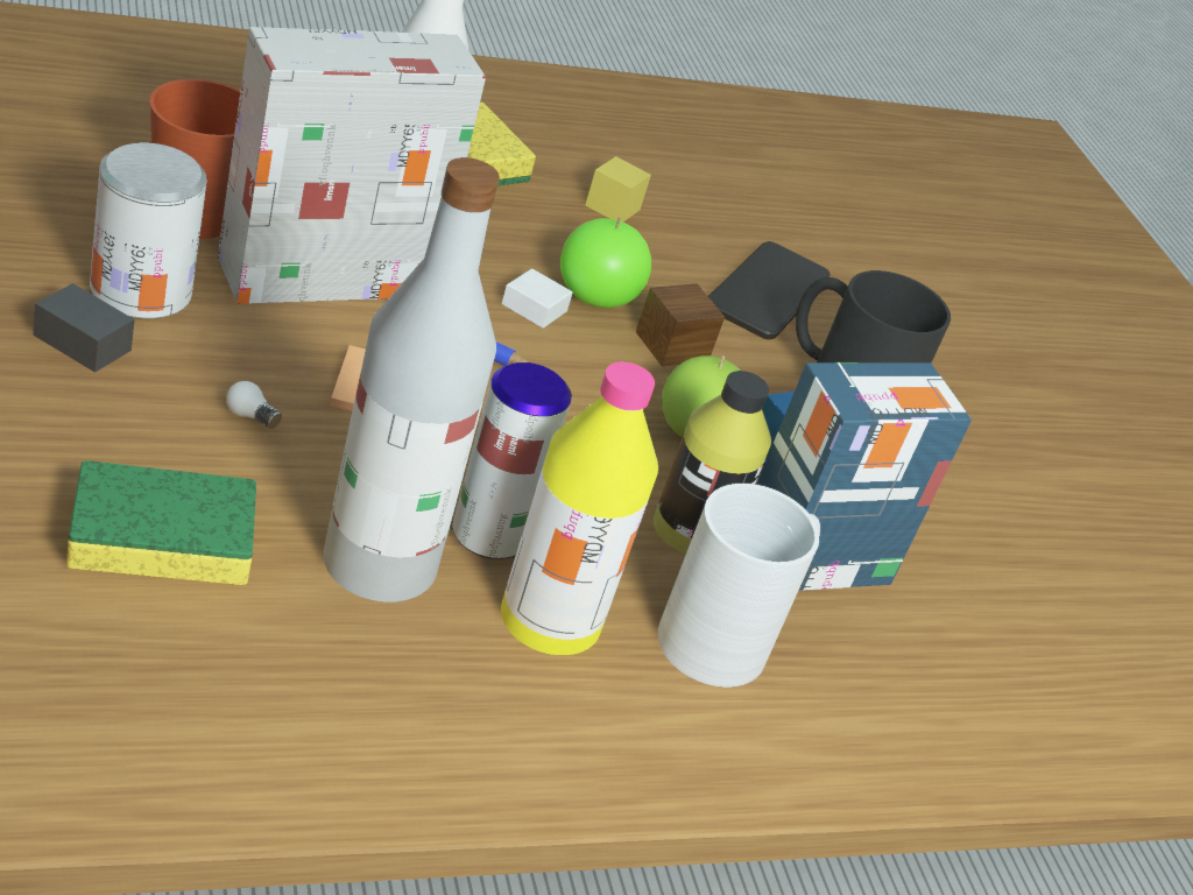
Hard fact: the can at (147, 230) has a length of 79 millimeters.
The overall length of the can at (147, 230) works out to 79 millimeters.
